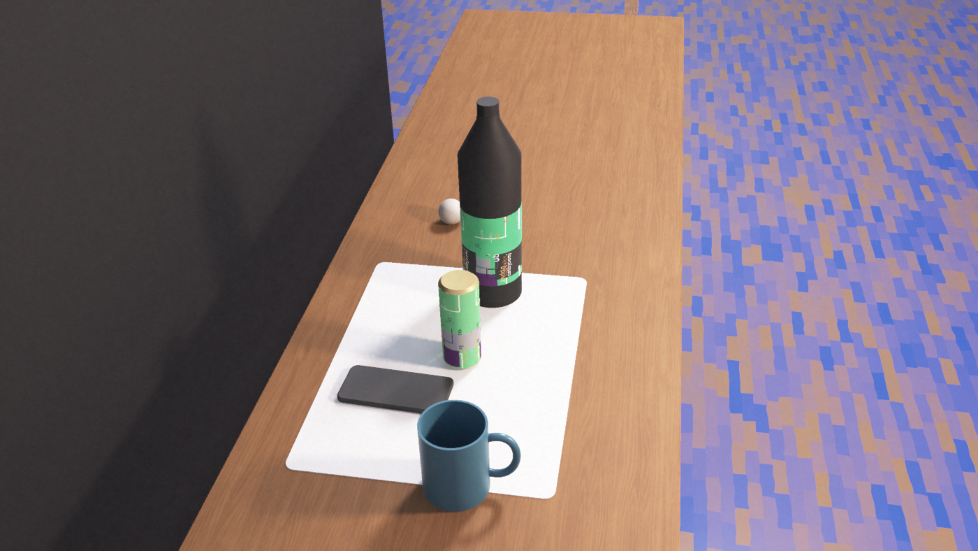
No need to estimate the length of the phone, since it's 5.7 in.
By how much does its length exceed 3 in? 2.7 in
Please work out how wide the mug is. approx. 4.7 in
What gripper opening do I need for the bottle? approx. 3.4 in
